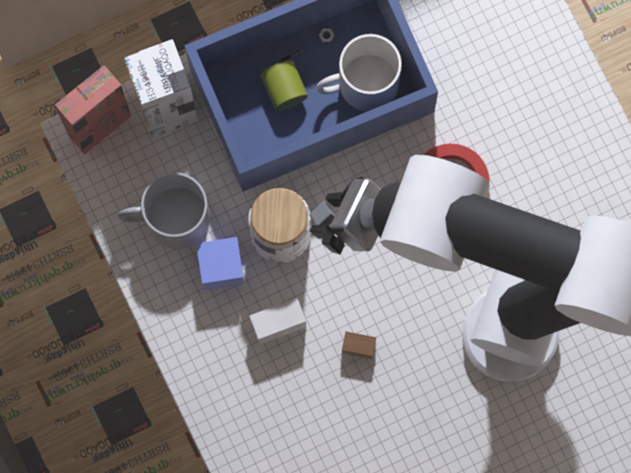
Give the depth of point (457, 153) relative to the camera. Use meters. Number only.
3.57
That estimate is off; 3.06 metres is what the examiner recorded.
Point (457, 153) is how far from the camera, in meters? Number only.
3.06
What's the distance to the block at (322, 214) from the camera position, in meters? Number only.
2.73
